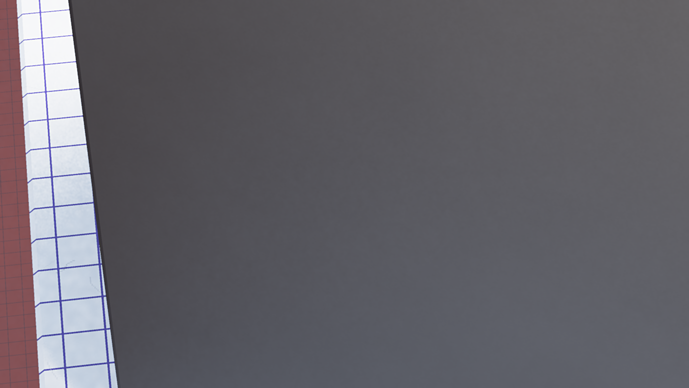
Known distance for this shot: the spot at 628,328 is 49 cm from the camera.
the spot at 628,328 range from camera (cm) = 49
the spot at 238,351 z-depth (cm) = 54.4
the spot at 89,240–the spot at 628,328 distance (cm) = 22
